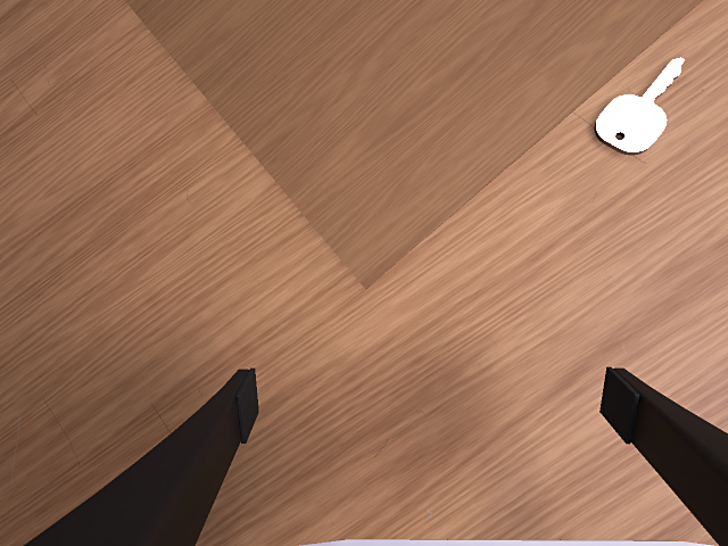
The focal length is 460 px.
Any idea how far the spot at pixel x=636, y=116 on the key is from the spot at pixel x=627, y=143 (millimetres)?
14
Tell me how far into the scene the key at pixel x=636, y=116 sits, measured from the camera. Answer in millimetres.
204
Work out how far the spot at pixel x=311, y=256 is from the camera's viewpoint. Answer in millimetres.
228
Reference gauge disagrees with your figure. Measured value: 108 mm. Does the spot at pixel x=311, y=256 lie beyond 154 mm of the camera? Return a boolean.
False
